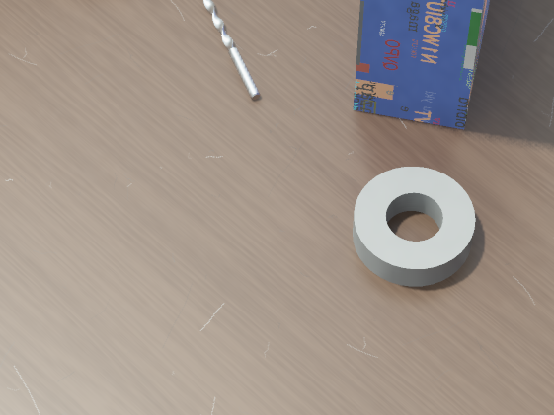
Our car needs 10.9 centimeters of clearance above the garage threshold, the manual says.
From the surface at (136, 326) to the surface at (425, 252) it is 16.4 centimeters.
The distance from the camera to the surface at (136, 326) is 113.6 centimeters.
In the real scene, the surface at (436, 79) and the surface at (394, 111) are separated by 4.5 centimeters, point to point.
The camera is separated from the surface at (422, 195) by 116.2 centimeters.
